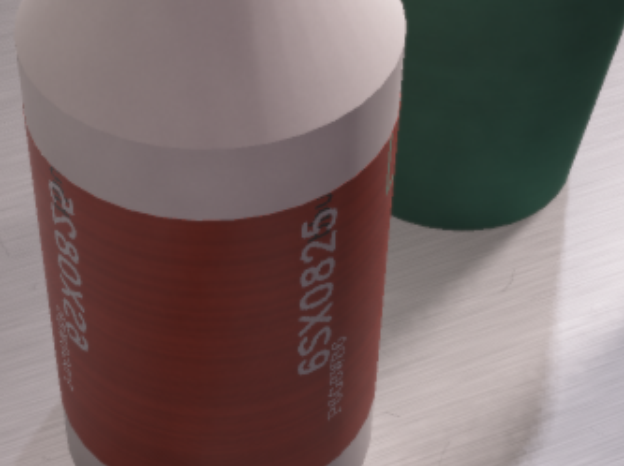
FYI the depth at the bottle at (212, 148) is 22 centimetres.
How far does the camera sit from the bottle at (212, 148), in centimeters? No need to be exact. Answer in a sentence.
In camera coordinates, the bottle at (212, 148) has a depth of 22 centimetres.
